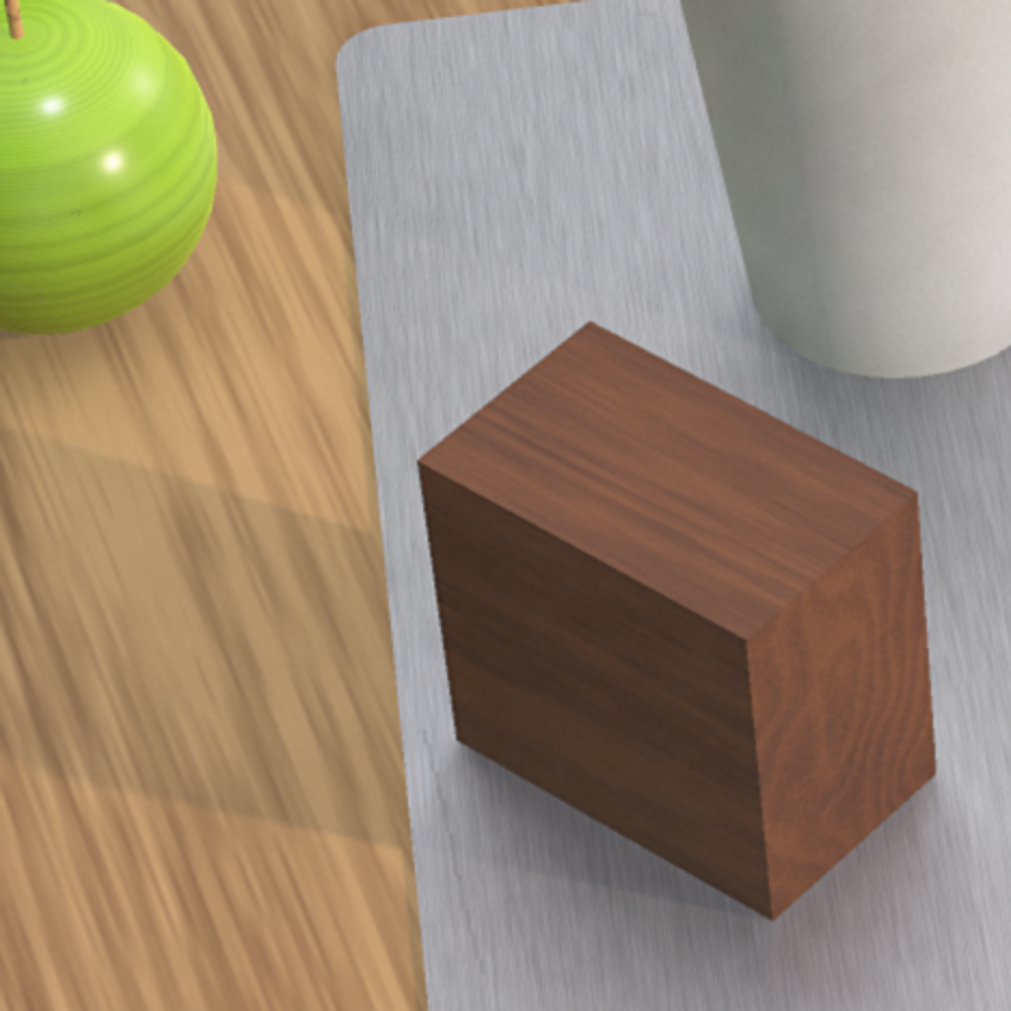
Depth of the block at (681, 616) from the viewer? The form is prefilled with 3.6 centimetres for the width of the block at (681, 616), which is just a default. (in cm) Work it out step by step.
Actual size ≈ 10.4 cm
Opposite edges: (417, 462), (935, 758)
Size in the image = √((935 − 417)² + (758 − 462)²) = 597 px
Focal length ≈ 6490 px
Distance from the camera = focal length × actual size / size in the image = 6490 × 10.4 / 597 = 113.1 cm
